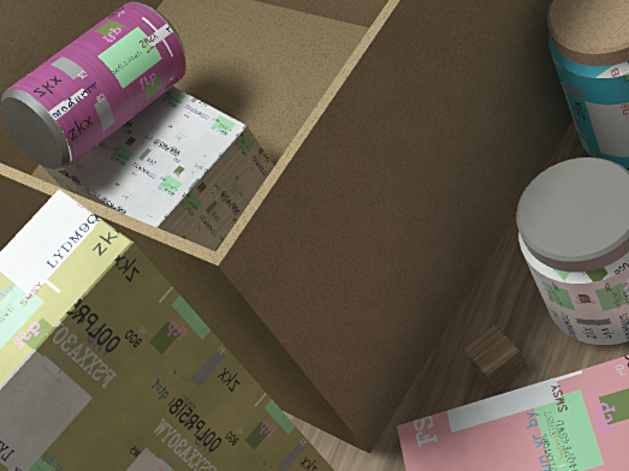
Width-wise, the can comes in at 0.06 m.
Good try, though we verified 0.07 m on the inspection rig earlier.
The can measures 0.07 m across.
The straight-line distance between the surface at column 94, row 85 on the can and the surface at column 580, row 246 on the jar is 0.37 m.
